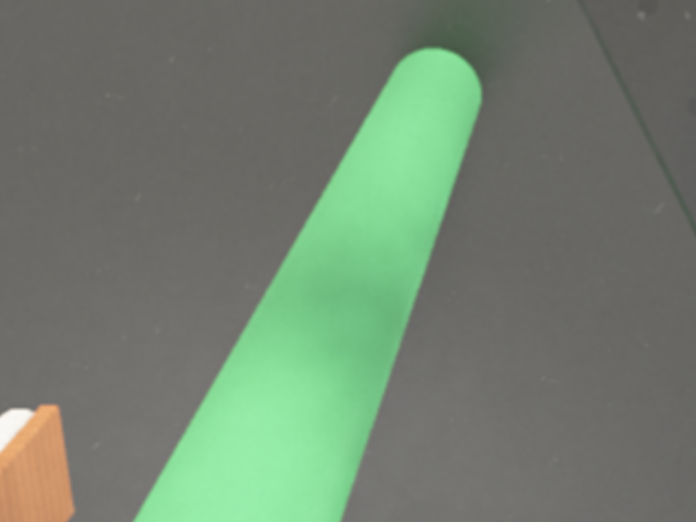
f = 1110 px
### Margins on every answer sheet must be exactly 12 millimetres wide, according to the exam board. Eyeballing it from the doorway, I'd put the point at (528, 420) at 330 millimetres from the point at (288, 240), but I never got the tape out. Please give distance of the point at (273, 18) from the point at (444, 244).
286 millimetres

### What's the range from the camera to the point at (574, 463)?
1266 millimetres

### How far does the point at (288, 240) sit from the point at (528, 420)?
336 millimetres

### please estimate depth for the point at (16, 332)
1342 millimetres

